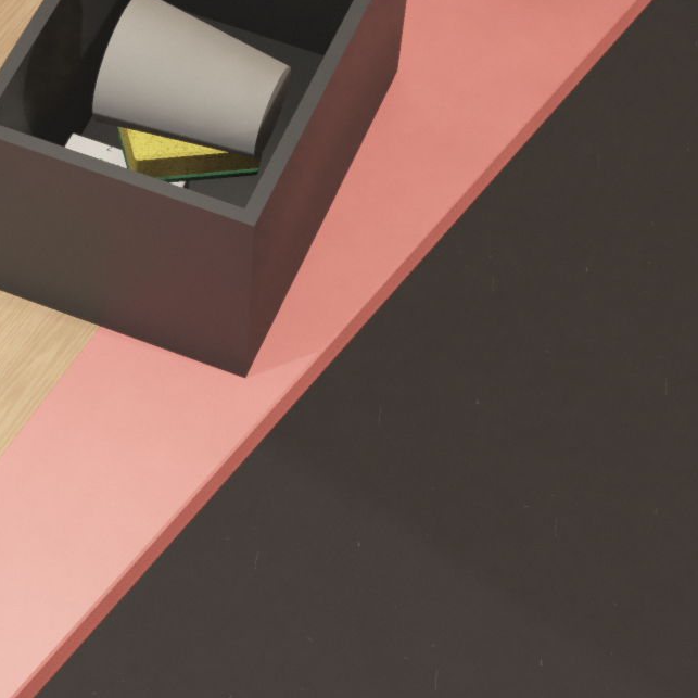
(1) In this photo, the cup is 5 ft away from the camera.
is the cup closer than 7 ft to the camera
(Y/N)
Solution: Y
